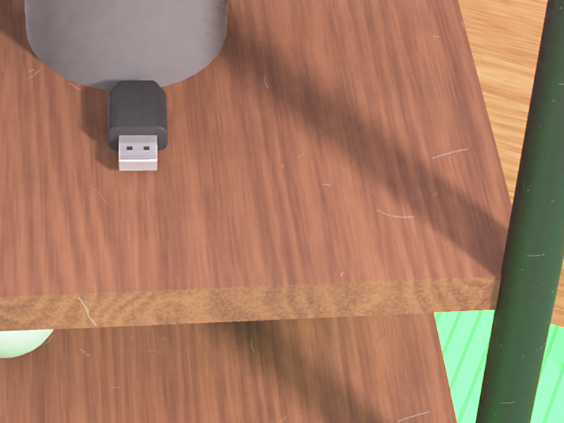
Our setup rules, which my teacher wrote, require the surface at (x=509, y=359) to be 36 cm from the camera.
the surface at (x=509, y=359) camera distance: 62.2 cm
